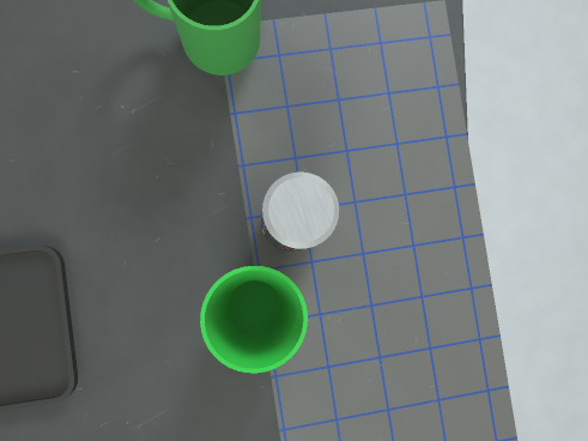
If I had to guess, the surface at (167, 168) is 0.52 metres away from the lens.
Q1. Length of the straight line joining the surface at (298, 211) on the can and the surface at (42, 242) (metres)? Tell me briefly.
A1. The surface at (298, 211) on the can and the surface at (42, 242) are 0.251 metres apart.

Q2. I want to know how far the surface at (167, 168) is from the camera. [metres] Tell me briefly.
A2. The camera sees the surface at (167, 168) at a depth of 0.549 metres.

